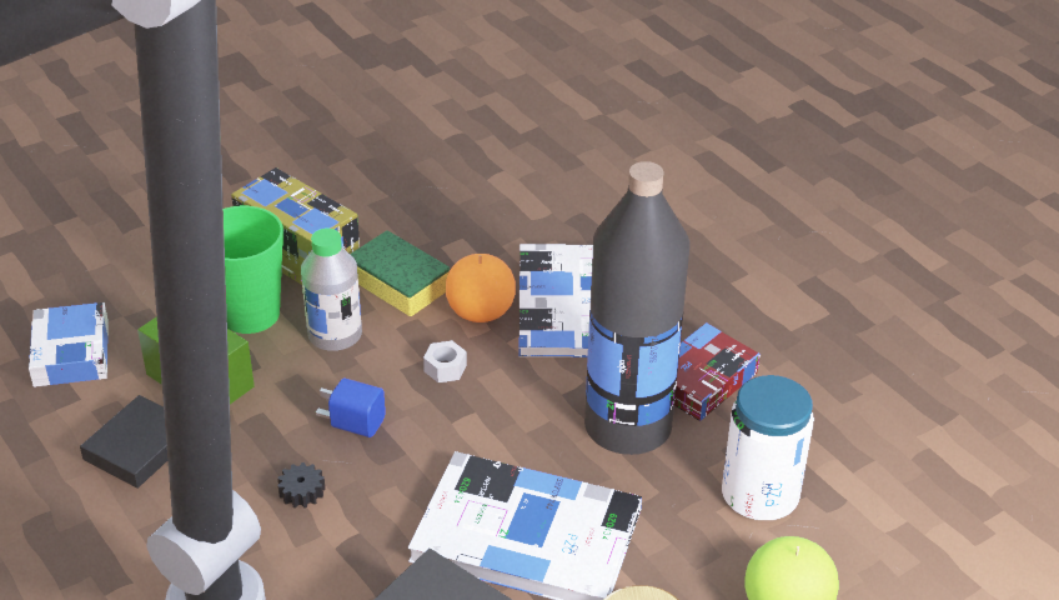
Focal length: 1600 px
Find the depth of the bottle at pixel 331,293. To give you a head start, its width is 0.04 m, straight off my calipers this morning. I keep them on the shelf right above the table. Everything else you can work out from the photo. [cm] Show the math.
Physical size ~ 4.0 cm (from the question)
Endpoints: (304, 292), (357, 286)
Apparent size = sqrt((357 - 304)**2 + (292 - 286)**2) = 53 px
Depth = focal length * physical size / apparent size = 1600 * 4.0 / 53 = 120.8 cm
